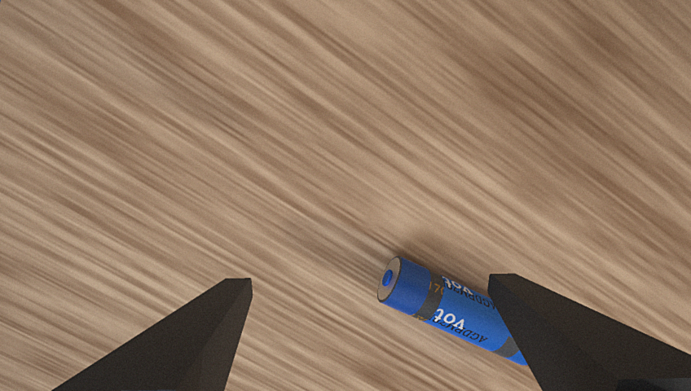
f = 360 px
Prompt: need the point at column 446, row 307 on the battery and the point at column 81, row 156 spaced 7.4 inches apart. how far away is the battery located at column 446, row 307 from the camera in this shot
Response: Around 5.7 inches.

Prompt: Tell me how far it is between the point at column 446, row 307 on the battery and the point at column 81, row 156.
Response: Roughly 6.4 inches.

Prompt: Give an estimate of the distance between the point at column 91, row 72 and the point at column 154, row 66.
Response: The distance is about 1 inch.

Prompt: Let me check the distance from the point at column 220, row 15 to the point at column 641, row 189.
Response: 7.2 inches

